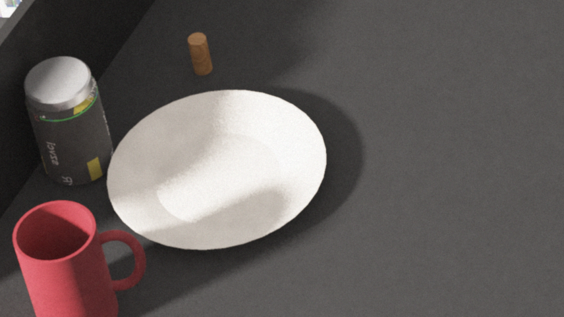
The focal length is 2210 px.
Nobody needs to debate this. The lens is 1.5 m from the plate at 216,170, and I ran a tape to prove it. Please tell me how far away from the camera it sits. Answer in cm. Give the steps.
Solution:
Depth = 150.0 cm (as stated)
So the depth is 150.0 cm.
